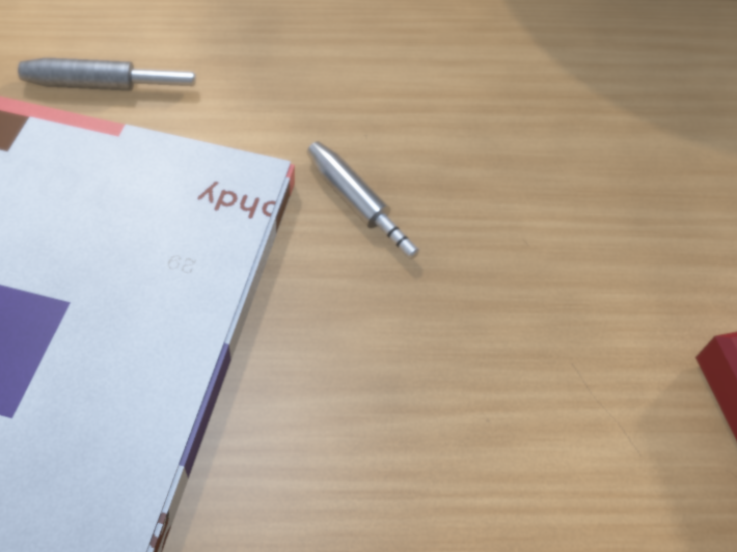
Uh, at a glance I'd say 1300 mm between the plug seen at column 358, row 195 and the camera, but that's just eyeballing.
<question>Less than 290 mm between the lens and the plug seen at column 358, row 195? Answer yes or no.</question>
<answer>yes</answer>
